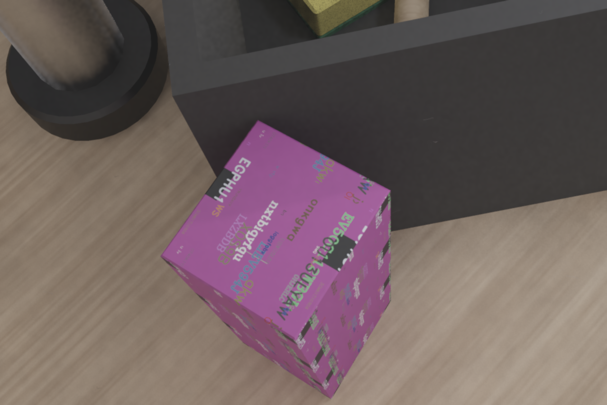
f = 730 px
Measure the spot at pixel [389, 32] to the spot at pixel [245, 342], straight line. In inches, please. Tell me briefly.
Straight line: 9.4 inches.

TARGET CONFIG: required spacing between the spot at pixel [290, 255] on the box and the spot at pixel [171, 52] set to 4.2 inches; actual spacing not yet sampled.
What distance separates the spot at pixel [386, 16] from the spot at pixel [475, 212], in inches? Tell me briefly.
Estimated: 6.8 inches.

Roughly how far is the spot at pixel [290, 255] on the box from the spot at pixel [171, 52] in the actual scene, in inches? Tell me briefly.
approx 3.9 inches

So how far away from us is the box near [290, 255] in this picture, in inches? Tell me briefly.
Depth: 12 inches.

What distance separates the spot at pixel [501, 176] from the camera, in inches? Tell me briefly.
I'd estimate 17.4 inches.

